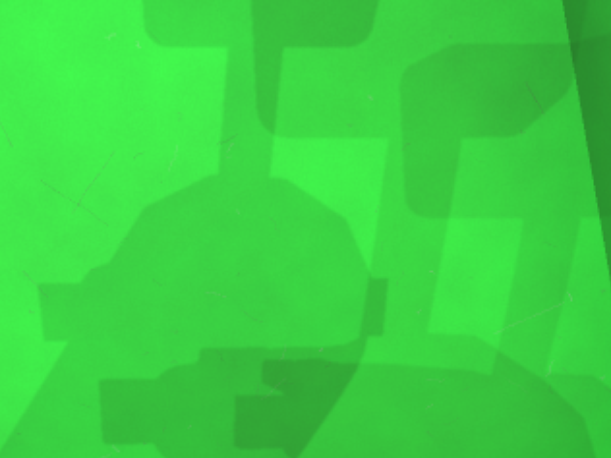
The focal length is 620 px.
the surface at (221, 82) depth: 18 cm
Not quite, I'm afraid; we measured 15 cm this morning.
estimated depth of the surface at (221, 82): 15 cm
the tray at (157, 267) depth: 16 cm
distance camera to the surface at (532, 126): 17 cm
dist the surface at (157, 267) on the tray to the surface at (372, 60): 7 cm
